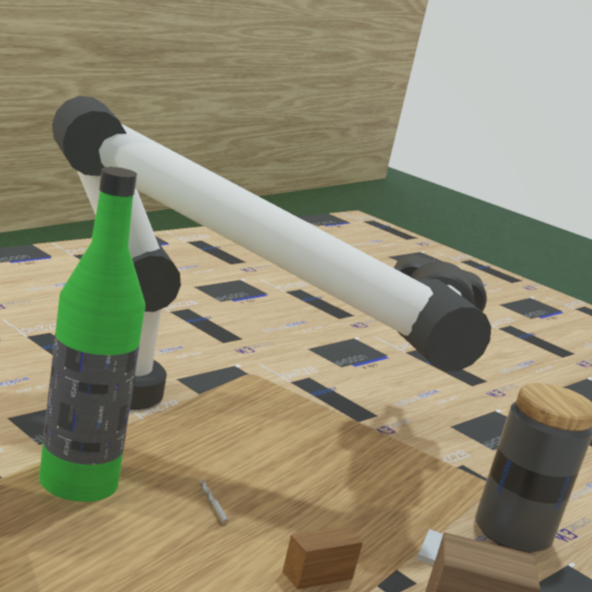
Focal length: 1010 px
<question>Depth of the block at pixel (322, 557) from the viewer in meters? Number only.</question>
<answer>0.855</answer>
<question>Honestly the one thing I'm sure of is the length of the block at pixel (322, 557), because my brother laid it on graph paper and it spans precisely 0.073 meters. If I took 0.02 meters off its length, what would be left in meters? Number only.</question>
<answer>0.053</answer>
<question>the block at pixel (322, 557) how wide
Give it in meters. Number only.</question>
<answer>0.051</answer>
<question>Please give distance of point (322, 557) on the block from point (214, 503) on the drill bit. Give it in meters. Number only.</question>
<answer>0.148</answer>
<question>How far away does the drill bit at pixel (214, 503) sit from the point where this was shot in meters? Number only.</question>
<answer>1.044</answer>
